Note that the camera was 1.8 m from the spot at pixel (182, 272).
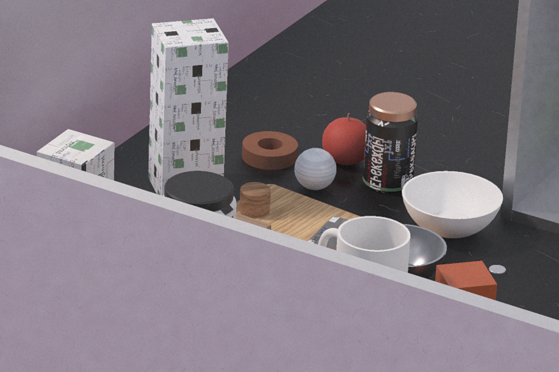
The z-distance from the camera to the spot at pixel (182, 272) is 1.8 m.
